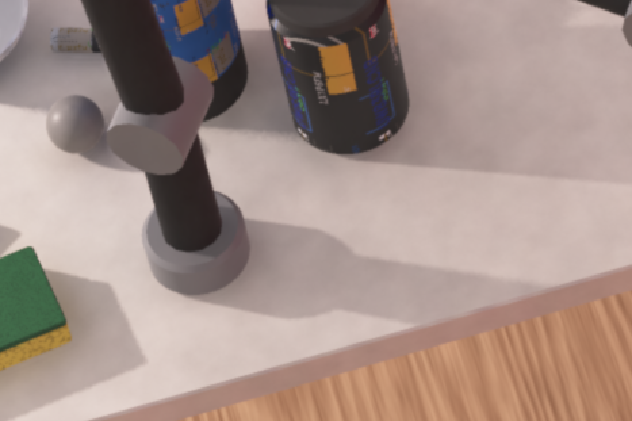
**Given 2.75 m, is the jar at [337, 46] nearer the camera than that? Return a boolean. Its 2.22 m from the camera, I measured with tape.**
True

